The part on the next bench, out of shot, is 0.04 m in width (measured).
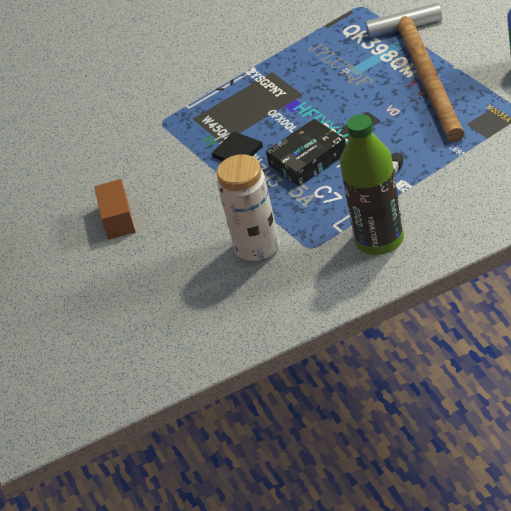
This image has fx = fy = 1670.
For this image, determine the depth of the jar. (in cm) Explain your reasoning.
True span: about 5.9 cm
Opposite edges: (224, 213), (269, 202)
Span in pixels = sqrt((269 - 224)^2 + (213 - 202)^2) = 46 px
Distance = focal length * true span / span in pixels = 1670 * 5.9 / 46 = 214.2 cm
